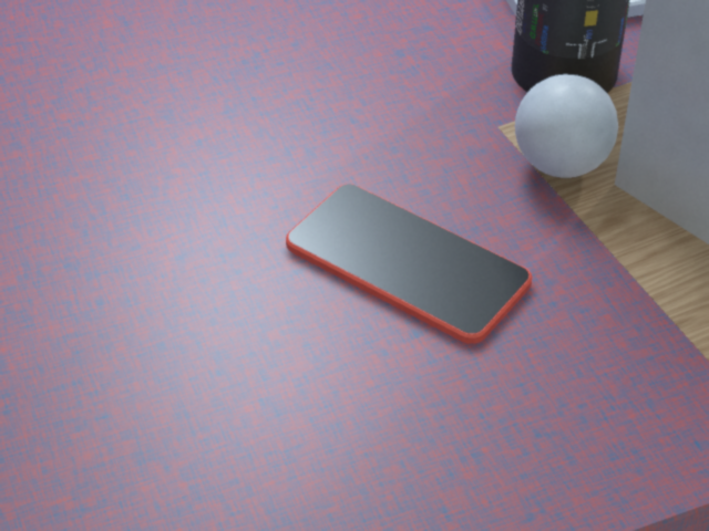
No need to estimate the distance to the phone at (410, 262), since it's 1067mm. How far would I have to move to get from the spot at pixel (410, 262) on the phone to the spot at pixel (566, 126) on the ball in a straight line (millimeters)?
151mm
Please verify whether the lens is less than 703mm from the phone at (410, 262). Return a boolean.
false
